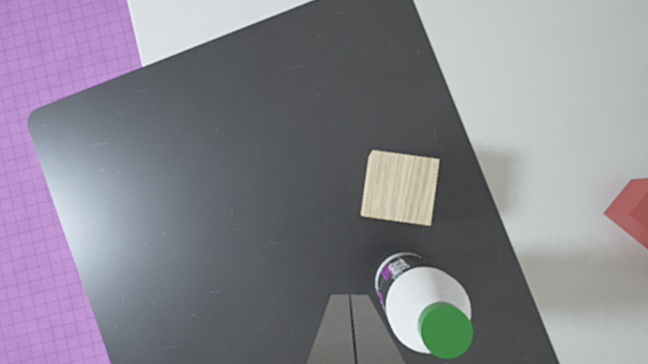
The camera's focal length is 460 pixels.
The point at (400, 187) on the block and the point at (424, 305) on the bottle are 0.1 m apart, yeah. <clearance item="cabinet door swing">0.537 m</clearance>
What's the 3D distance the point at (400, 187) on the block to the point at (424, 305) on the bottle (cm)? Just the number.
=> 10
